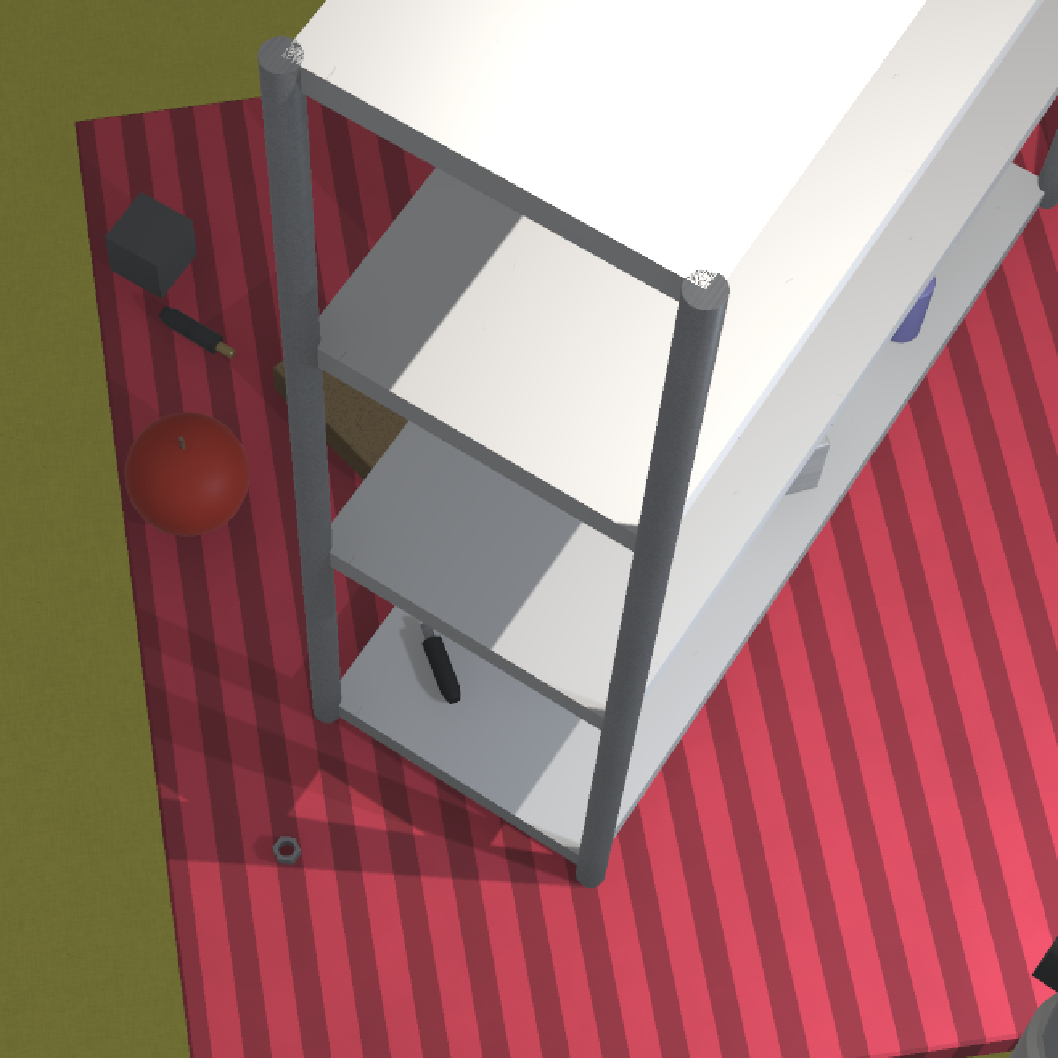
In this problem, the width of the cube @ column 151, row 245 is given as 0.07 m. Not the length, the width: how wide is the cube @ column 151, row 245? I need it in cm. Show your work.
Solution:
Real span = 7.0 cm (your figure)
There's nothing to calculate: the width is 7.0 cm.
